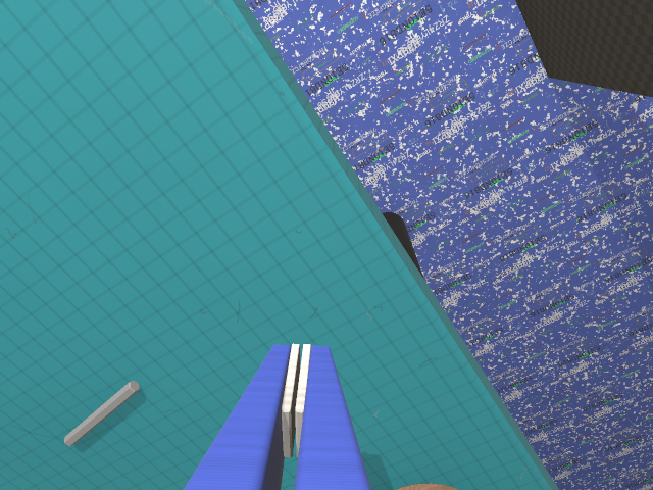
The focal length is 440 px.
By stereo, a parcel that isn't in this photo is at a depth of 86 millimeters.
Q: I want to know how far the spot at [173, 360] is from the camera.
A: 195 millimeters
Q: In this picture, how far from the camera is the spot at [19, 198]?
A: 164 millimeters
